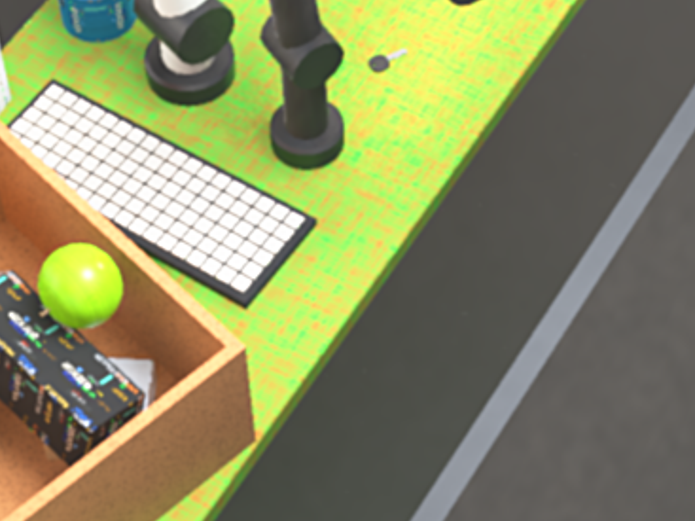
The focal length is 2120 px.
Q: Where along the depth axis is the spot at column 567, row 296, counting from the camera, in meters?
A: 1.65m
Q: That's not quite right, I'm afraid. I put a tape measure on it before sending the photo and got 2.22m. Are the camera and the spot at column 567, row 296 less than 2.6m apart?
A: Yes
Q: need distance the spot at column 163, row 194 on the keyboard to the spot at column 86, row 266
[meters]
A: 0.39m
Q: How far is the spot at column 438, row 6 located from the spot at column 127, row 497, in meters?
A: 1m
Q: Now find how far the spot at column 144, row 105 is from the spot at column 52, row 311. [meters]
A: 0.55m
